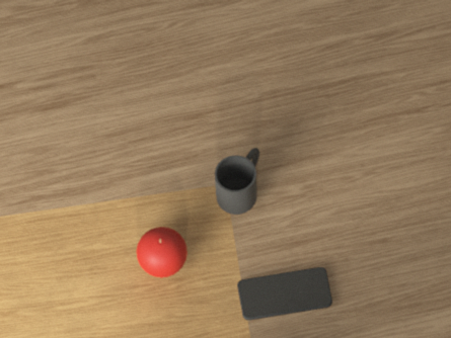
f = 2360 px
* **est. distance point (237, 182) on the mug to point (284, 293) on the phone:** 0.21 meters
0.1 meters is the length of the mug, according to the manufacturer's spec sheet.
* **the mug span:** 0.1 meters
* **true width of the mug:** 0.07 meters
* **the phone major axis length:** 0.15 meters
